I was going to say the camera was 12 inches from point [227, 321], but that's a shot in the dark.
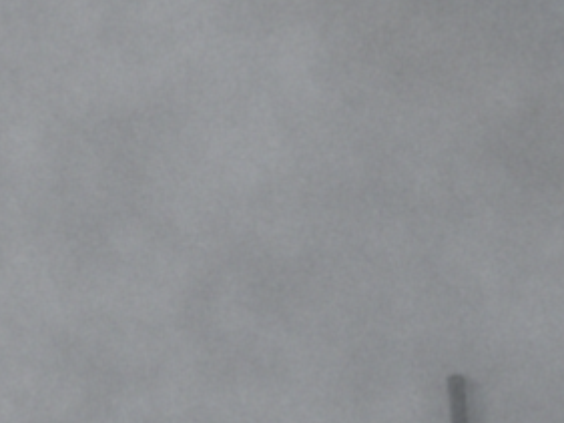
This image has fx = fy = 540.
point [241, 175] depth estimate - 9.1 inches.
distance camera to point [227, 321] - 9.7 inches.
